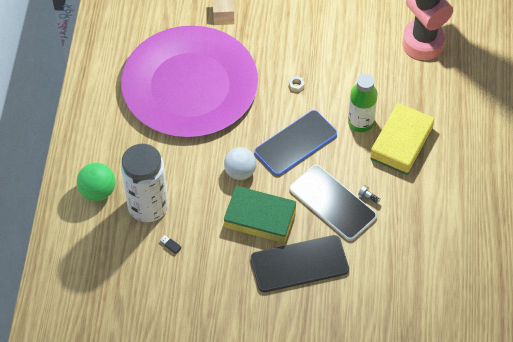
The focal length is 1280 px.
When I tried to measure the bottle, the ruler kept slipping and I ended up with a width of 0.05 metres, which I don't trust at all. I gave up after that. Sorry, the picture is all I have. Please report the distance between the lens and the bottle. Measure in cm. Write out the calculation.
True span ≈ 4.6 cm
Opposite edges: (350, 101), (376, 104)
Span in the image = √((376 - 350)² + (104 - 101)²) = 26 px
Distance = focal length × true span / span in the image = 1280 × 4.6 / 26 = 226.5 cm
